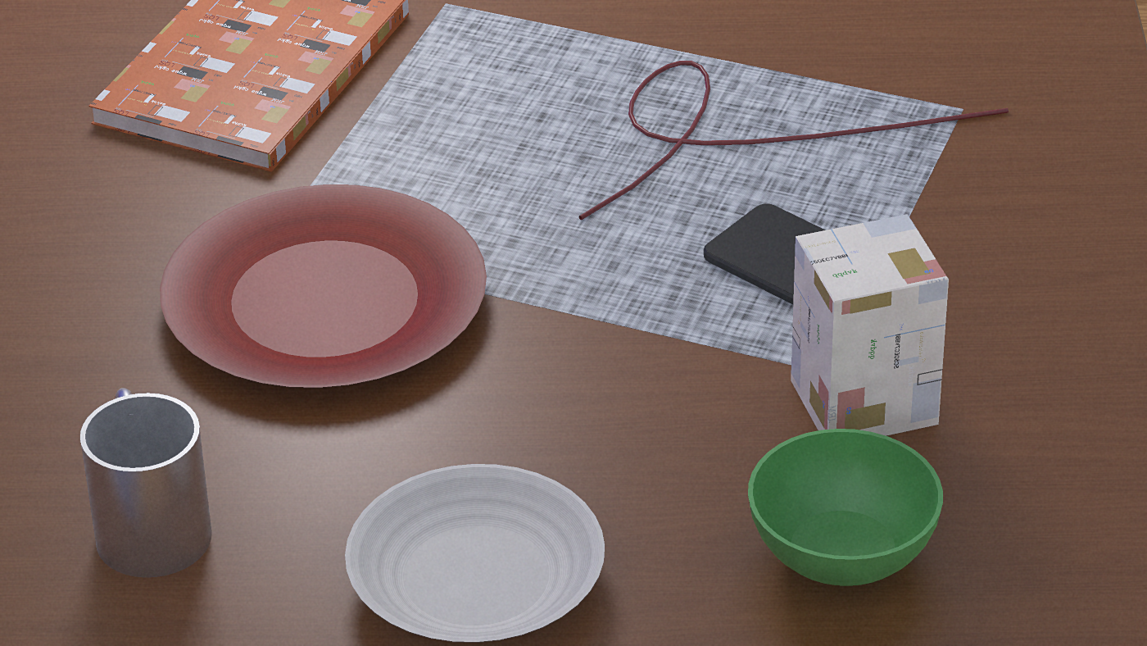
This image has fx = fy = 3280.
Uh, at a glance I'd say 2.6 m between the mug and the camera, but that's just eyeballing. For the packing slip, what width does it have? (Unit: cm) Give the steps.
Depth ≈ 200.3 cm
Edges: (88, 489), (204, 474)
Apparent span = √((204 - 88)² + (489 - 474)²) = 117 px
Real span = depth × apparent span / focal length = 200.3 × 117 / 3280 = 7.1 cm
